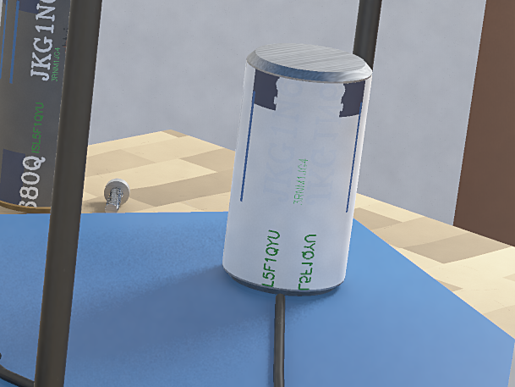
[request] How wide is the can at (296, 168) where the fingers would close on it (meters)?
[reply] 0.07 m
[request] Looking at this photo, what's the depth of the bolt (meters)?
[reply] 1.6 m
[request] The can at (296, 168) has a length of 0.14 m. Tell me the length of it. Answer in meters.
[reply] 0.14 m
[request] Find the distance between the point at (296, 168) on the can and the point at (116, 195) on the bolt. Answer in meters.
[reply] 0.22 m
